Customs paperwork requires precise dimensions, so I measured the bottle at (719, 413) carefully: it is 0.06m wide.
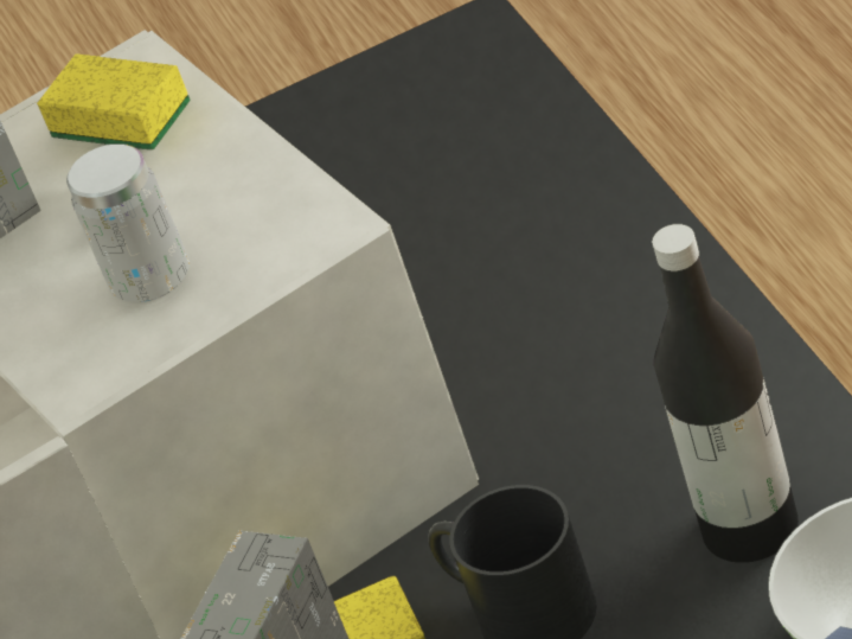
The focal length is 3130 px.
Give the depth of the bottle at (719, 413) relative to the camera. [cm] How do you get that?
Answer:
Real span = 6.0 cm (from the question)
Endpoints: (665, 406), (763, 379)
Span in the image = sqrt((763 - 665)**2 + (406 - 379)**2) = 102 px
Distance = focal length * real span / span in the image = 3130 * 6.0 / 102 = 184.1 cm
